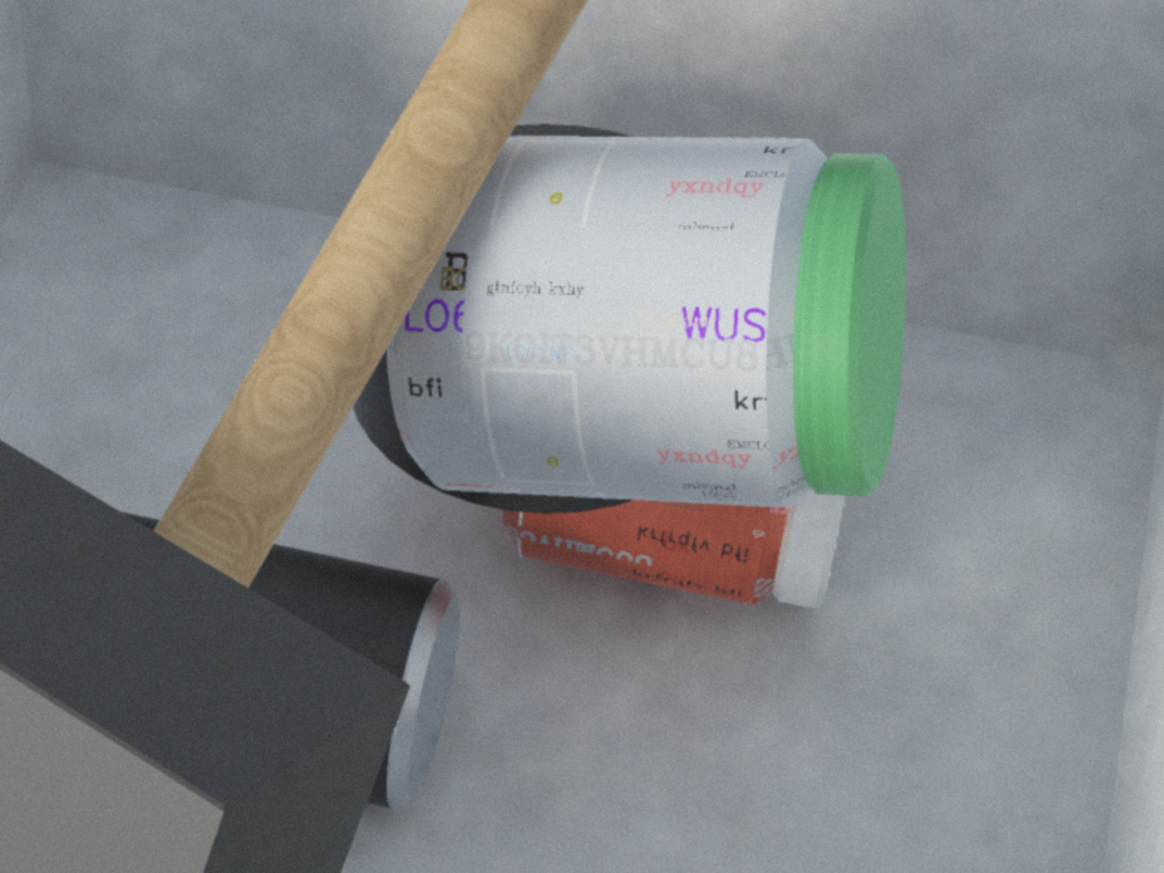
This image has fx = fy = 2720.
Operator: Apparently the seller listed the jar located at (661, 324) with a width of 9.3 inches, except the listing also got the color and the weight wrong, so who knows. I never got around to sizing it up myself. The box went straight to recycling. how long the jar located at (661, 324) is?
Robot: 4.8 inches.
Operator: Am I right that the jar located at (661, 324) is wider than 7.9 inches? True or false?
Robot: False.
